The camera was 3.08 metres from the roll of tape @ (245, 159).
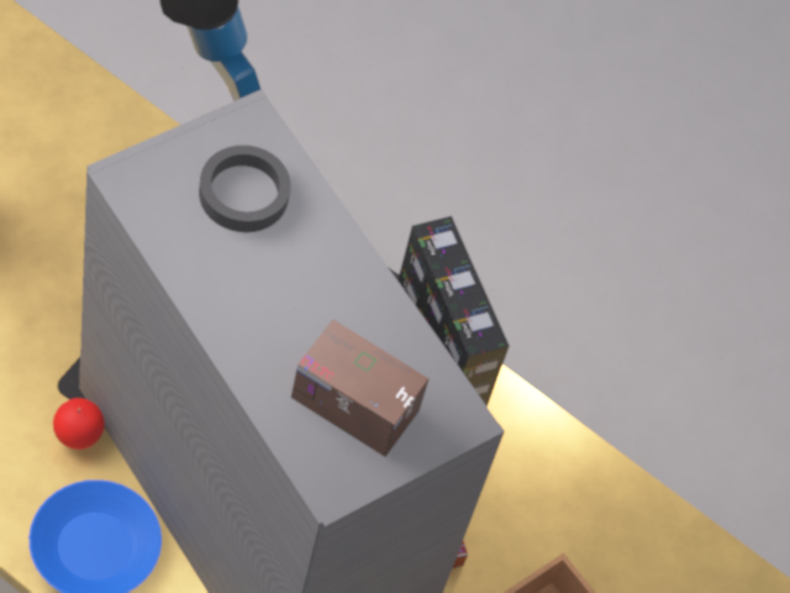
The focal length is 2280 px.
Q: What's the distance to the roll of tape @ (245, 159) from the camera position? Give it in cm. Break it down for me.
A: Distance from the camera: about 308.0 cm (your figure)
No estimate is needed, so the answer is 308.0 cm.
